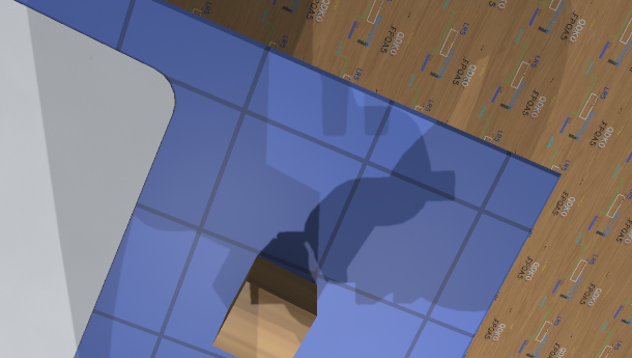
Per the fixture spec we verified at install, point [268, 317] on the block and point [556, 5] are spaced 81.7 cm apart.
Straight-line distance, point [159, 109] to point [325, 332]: 9.7 cm.
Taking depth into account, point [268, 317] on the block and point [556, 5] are 81.7 cm apart.
